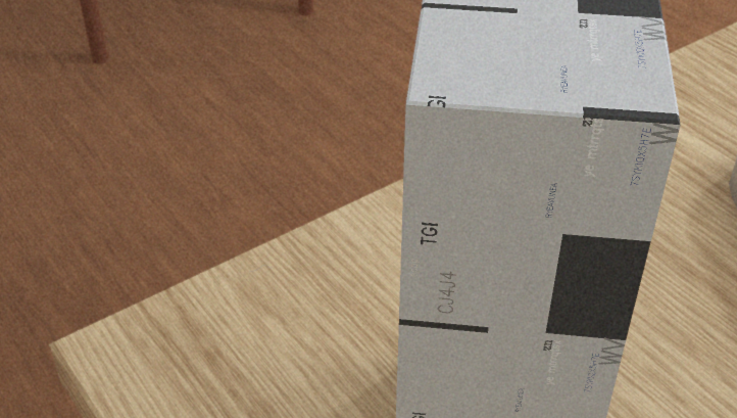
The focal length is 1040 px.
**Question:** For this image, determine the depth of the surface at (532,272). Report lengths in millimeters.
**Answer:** 310

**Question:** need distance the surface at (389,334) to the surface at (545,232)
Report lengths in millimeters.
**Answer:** 177

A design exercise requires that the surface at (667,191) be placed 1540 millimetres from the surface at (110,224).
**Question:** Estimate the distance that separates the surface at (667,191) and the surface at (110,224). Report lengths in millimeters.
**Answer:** 1078

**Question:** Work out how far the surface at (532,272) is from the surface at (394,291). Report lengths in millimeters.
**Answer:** 178

